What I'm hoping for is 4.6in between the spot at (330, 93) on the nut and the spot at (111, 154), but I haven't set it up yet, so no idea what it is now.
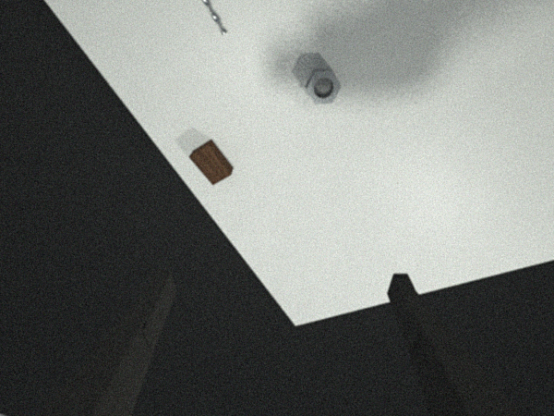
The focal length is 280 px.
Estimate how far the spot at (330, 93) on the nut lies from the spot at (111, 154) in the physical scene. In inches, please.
roughly 49.4in
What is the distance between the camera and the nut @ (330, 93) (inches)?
roughly 14.3in
